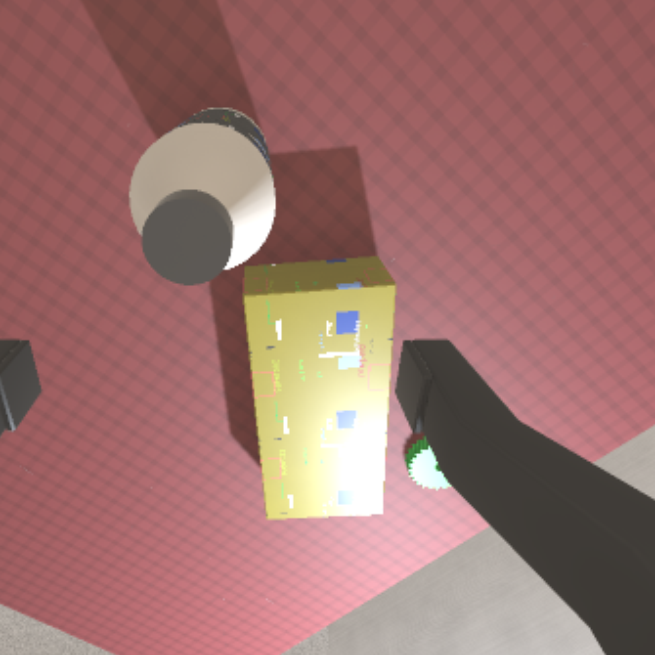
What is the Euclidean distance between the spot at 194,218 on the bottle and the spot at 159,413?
282 mm
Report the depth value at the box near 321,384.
326 mm
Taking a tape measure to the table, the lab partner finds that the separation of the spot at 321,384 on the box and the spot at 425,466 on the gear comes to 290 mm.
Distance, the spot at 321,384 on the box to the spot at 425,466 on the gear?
290 mm
